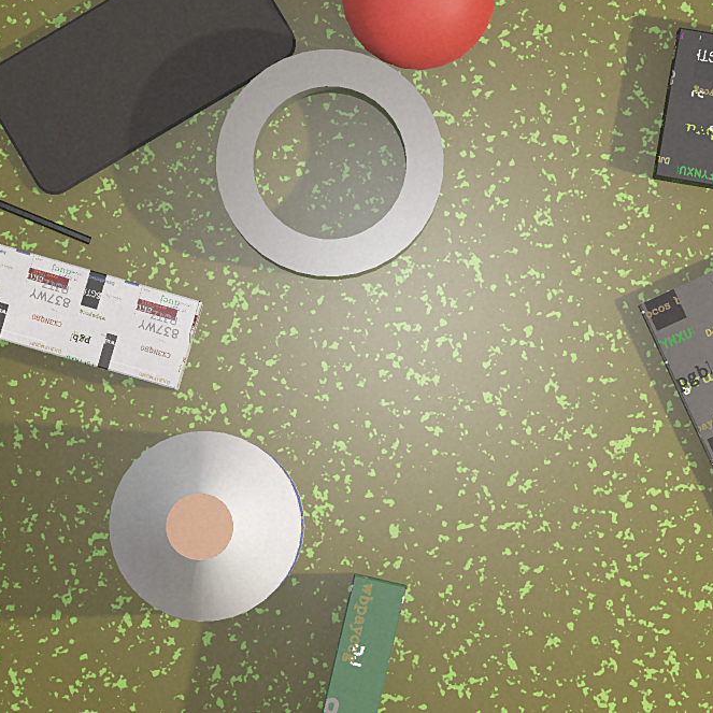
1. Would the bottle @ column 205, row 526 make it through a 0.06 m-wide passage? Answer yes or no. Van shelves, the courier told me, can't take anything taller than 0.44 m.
no
